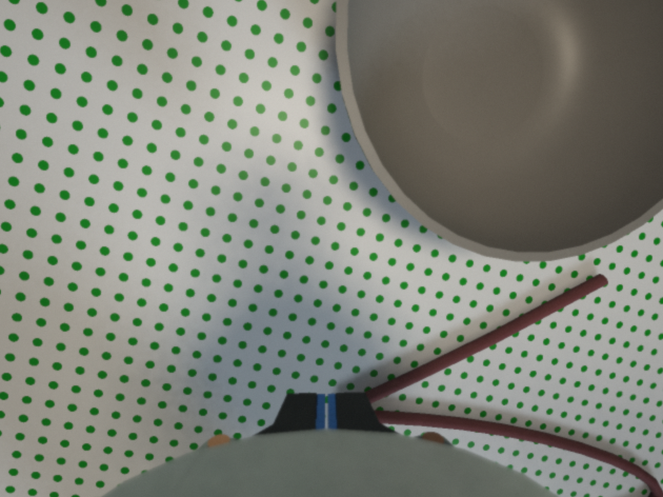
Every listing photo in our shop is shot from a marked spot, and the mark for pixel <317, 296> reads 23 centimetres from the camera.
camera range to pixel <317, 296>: 23 centimetres
